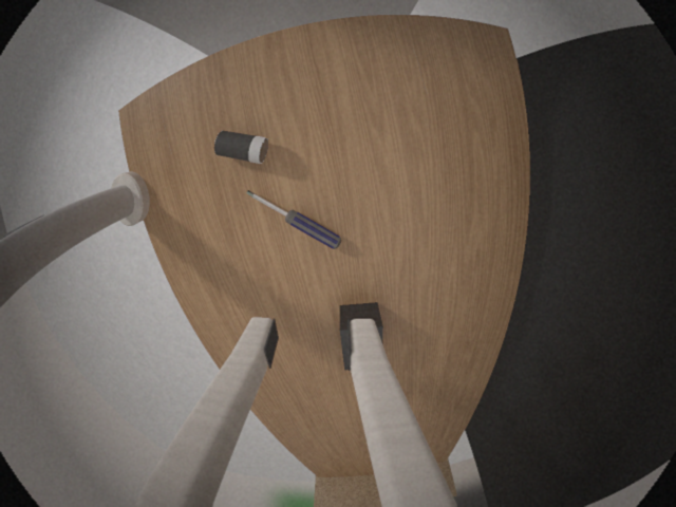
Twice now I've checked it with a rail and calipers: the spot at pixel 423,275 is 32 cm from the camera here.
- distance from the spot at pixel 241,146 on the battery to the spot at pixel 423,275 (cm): 27.7
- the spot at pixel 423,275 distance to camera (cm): 32
